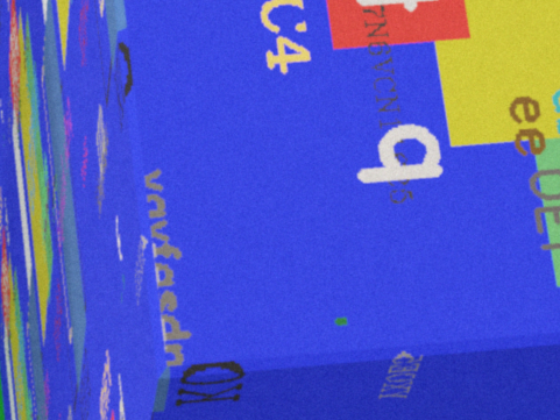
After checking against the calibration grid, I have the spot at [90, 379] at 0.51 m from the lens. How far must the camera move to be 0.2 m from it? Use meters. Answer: 0.31 m
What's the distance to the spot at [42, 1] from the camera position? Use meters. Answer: Approx. 0.55 m
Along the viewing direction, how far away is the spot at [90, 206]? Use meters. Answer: Approx. 0.48 m
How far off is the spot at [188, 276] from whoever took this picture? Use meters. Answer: Approx. 0.4 m
